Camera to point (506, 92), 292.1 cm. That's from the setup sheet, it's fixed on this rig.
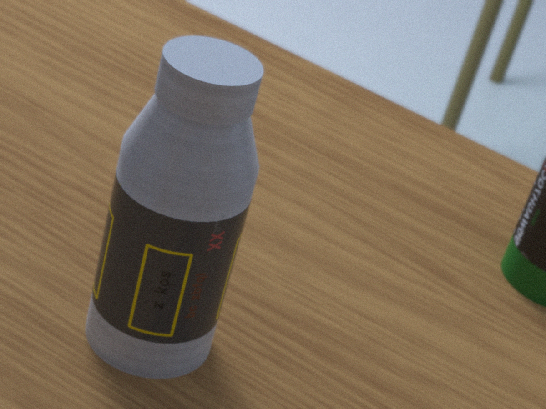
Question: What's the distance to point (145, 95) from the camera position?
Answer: 70.4 cm

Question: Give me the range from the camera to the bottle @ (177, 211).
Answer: 45.5 cm

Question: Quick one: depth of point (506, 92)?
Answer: 292.1 cm

